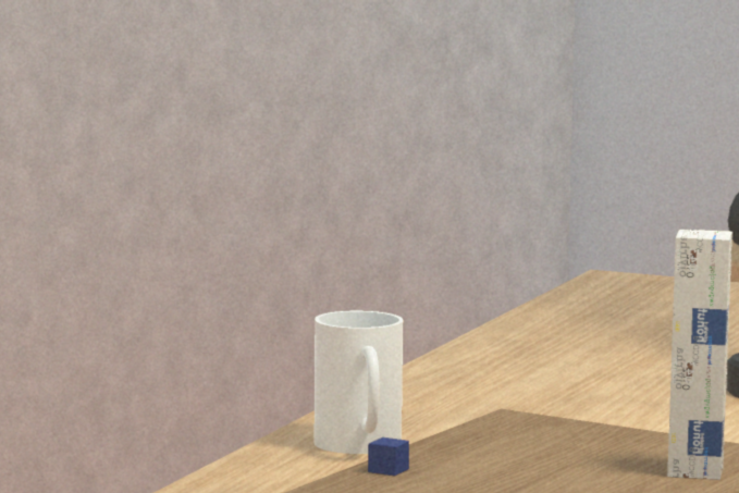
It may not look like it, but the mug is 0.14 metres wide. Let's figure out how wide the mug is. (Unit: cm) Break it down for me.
Physical size = 14.0 cm (as stated)
There's nothing to calculate: the width is 14.0 cm.
